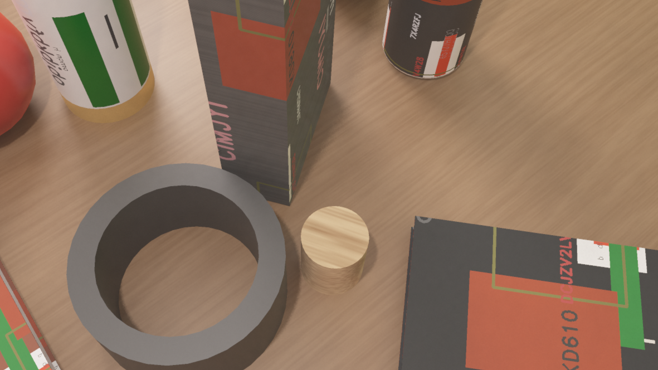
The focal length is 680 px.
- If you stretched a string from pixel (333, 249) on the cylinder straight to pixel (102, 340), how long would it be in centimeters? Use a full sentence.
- A straight line from pixel (333, 249) on the cylinder to pixel (102, 340) would be 11.4 centimetres long.
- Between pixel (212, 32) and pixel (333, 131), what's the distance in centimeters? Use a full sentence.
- A straight line from pixel (212, 32) to pixel (333, 131) would be 15.3 centimetres long.
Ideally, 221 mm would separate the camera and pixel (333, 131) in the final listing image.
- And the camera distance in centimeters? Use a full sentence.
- The range from the camera to pixel (333, 131) is 41.2 centimetres.
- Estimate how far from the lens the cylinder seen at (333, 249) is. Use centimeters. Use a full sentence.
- The distance from the camera to the cylinder seen at (333, 249) is 33.4 centimetres.
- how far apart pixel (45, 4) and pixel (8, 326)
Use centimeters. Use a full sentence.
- The vector from pixel (45, 4) to pixel (8, 326) has a length of 15.3 centimetres.
